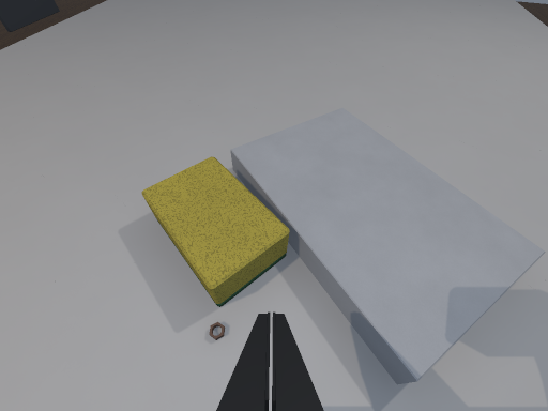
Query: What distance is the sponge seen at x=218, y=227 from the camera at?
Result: 7.4 in
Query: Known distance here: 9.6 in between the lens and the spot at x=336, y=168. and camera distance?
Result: 9.6 in
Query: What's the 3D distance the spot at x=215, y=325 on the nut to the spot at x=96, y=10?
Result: 30 in
